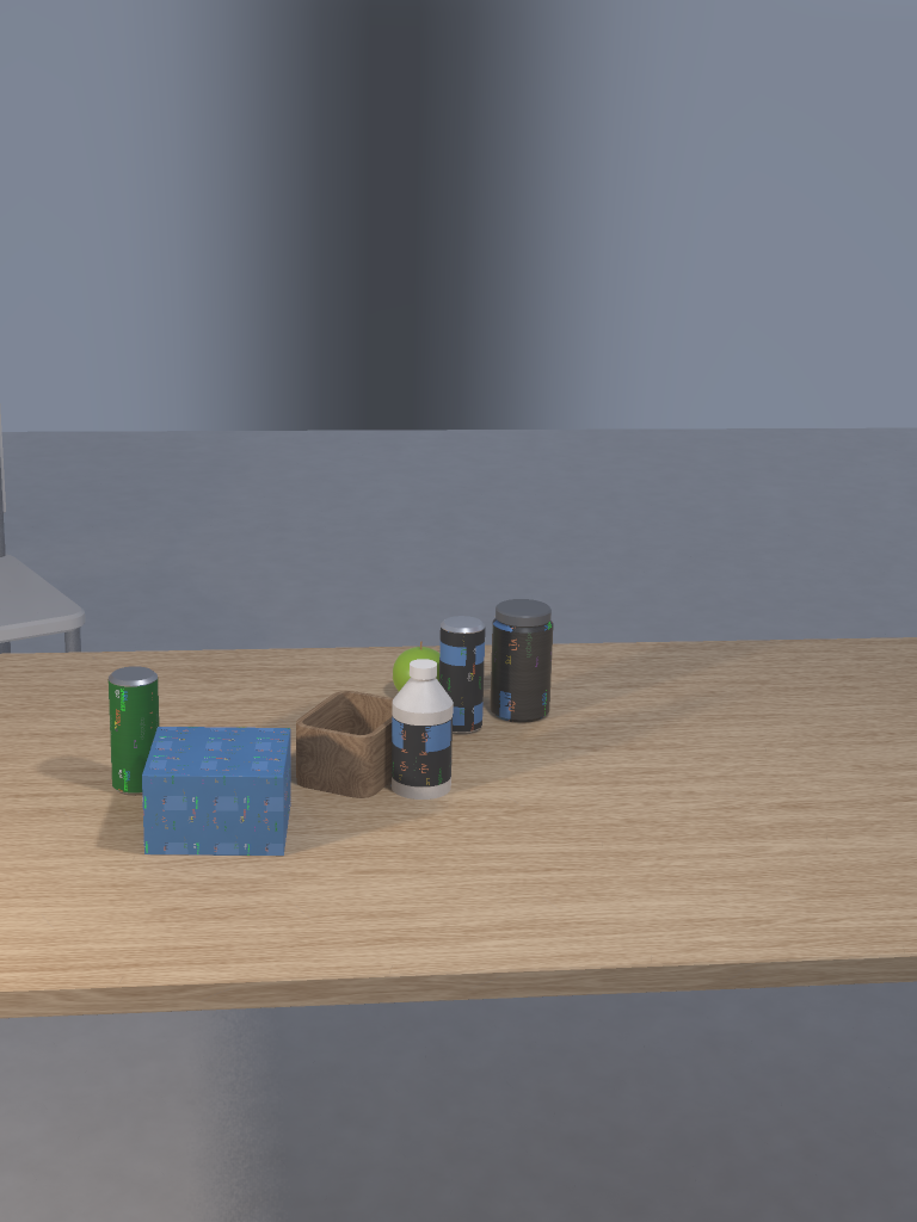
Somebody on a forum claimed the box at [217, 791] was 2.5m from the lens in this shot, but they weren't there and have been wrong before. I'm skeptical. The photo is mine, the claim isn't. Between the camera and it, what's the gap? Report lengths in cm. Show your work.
True size ≈ 15.0 cm
Endpoints: (142, 791), (290, 791)
Size in the image = 290 − 142 = 148 px
Focal length ≈ 1910 px
Depth = focal length × true size ÷ size in the image = 1910 × 15.0 ÷ 148 = 193.6 cm
